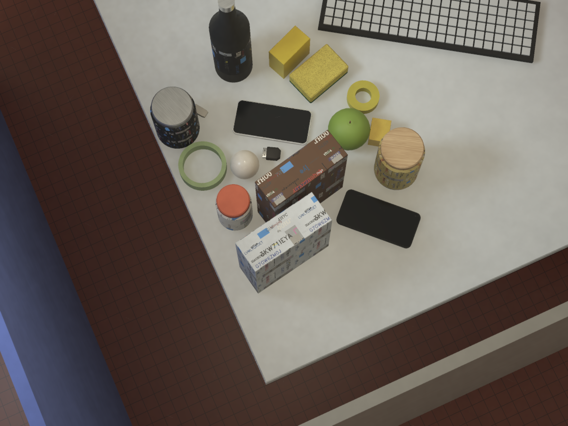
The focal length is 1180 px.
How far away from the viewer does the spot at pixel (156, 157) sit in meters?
3.01

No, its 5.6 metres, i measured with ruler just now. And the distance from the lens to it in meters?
5.6

